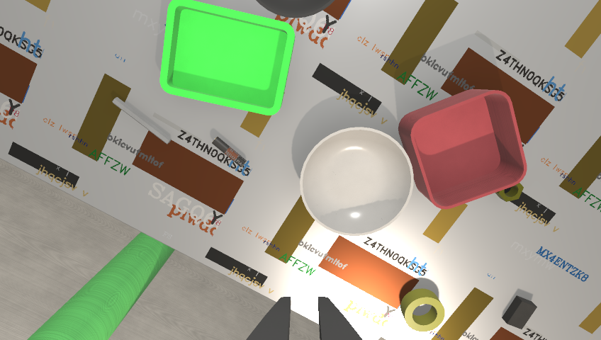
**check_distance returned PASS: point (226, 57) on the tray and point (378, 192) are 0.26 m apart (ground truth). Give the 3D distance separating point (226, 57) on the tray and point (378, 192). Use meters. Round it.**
0.26 m

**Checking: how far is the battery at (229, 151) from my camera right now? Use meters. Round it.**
0.44 m

